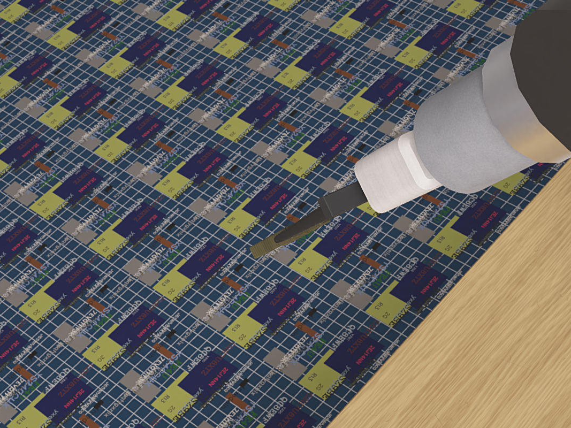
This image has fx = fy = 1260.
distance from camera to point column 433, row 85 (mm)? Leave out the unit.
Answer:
2207
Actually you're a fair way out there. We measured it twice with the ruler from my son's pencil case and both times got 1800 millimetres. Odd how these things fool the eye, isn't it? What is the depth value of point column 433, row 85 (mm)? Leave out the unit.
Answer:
1800
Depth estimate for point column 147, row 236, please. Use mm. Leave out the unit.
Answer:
1702
